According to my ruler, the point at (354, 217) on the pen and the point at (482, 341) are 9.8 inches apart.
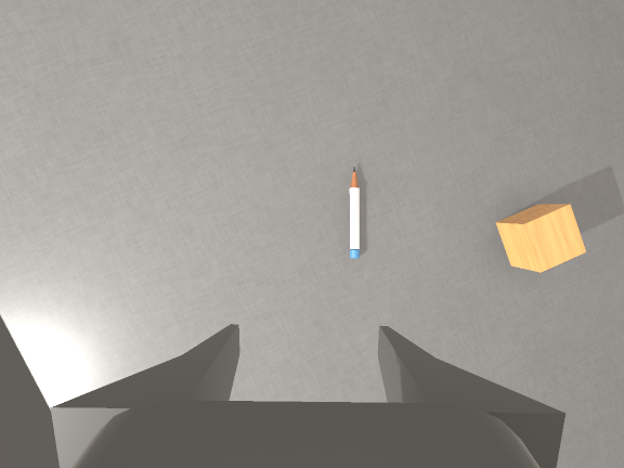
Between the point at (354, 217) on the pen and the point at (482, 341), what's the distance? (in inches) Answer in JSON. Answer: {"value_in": 9.8}
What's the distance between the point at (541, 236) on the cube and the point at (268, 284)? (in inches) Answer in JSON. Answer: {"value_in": 13.3}
